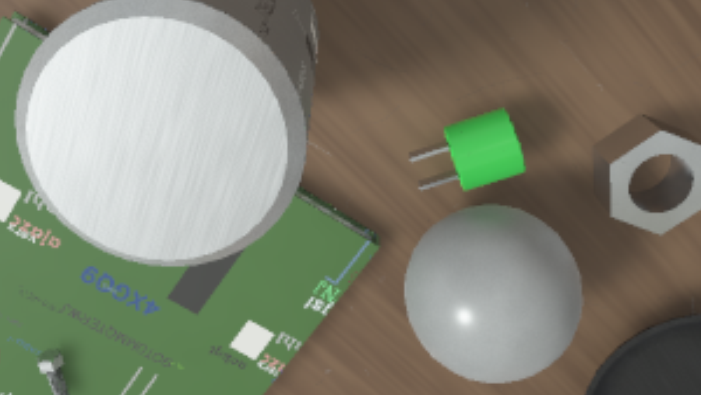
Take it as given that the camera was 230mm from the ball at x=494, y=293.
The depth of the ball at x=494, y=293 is 230mm.
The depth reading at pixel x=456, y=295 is 234mm.
